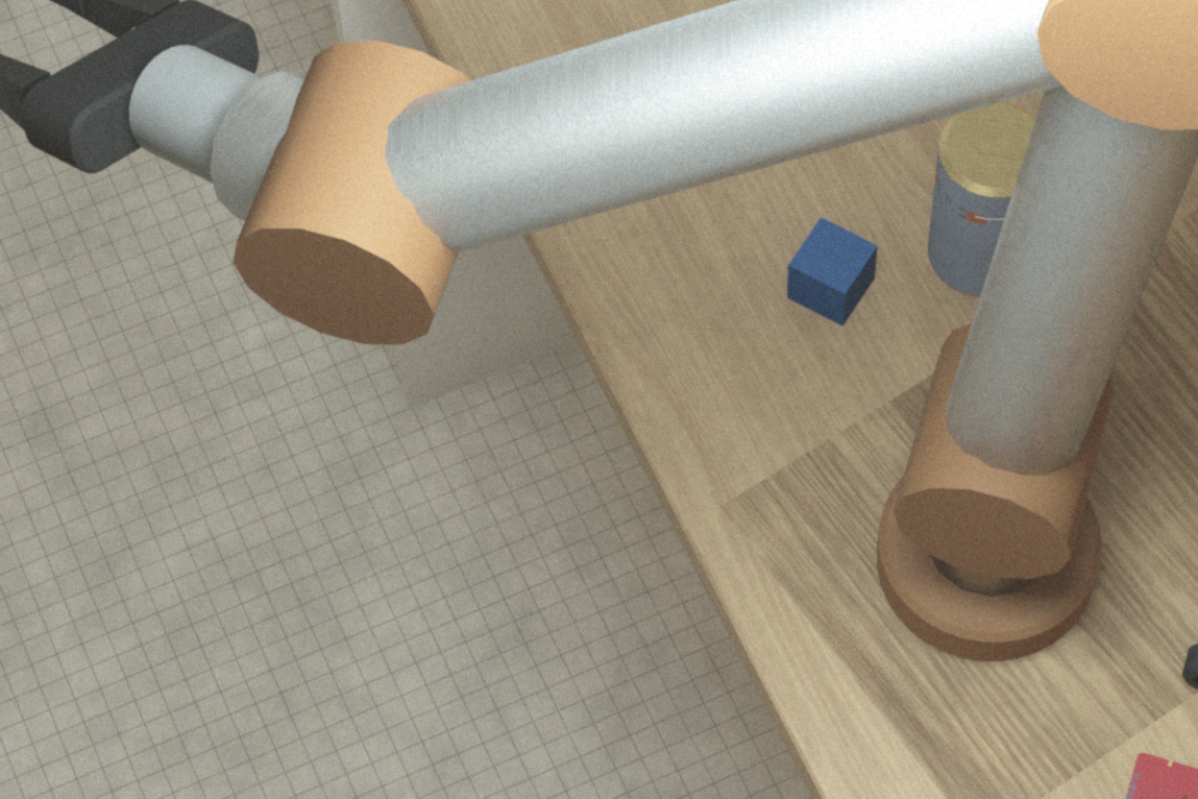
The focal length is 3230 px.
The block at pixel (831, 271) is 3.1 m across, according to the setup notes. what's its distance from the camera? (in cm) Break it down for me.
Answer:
3.1 m can't be right, so I'll go by the picture.
Real size ≈ 4.9 cm
Endpoints: (796, 253), (867, 289)
Size in the image = √((867 - 796)² + (289 - 253)²) = 80 px
Distance from the camera = focal length · real size / size in the image = 3230 · 4.9 / 80 = 197.8 cm
